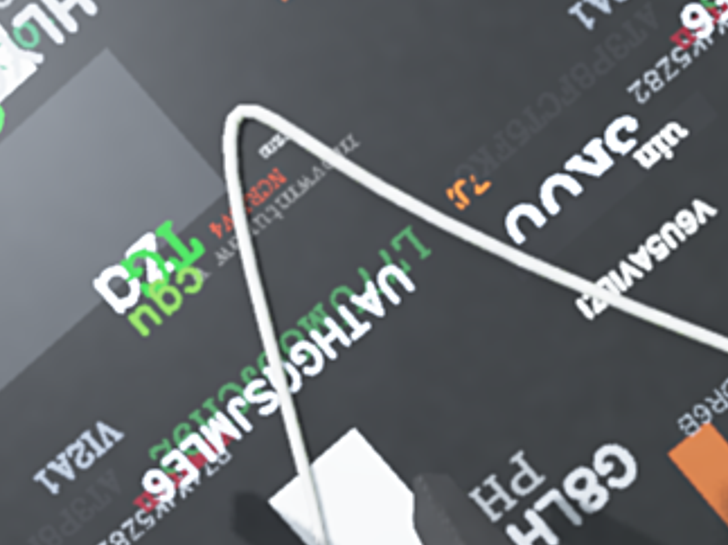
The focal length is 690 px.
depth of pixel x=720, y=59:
194 mm
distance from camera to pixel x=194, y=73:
177 mm
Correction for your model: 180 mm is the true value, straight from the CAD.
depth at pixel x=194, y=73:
180 mm
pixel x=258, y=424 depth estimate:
186 mm
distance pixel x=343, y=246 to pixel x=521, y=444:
74 mm
